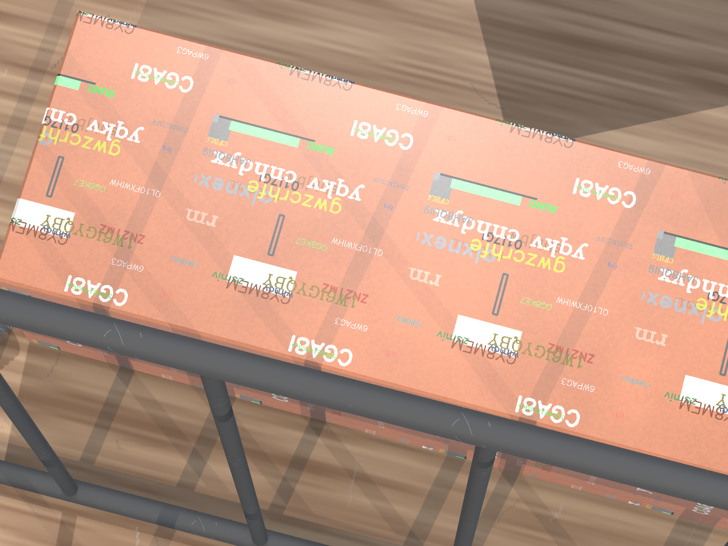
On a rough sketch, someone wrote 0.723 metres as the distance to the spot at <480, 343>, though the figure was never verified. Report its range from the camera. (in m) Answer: Approximately 0.581 metres.
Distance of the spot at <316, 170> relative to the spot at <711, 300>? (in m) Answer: Approximately 0.099 metres.
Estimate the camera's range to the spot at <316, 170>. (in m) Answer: Approximately 0.591 metres.
